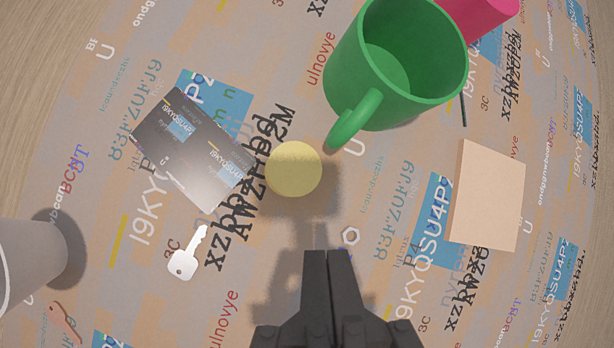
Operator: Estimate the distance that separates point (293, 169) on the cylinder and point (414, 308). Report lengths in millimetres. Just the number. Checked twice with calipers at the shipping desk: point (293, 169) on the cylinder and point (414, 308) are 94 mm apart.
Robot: 94
